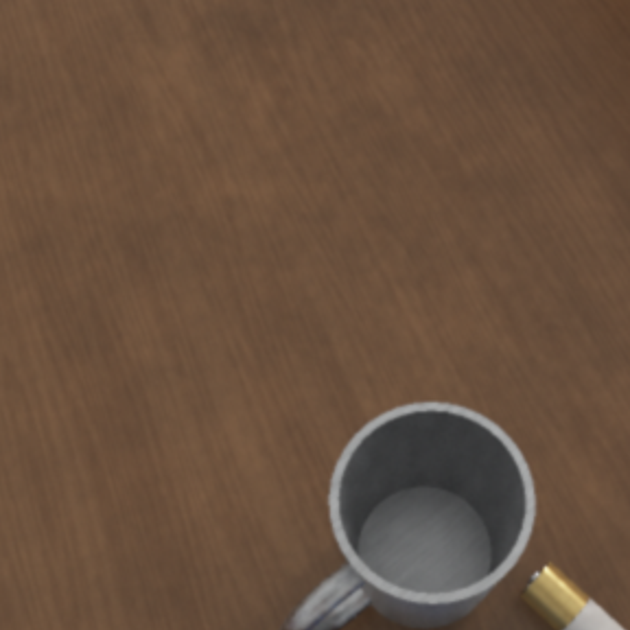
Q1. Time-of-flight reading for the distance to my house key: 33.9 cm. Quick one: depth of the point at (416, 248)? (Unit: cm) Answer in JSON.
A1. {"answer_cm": 39.9}

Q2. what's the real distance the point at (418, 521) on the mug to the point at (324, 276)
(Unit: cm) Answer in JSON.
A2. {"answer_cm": 14.8}

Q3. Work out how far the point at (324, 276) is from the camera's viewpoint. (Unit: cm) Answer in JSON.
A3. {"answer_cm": 39.7}

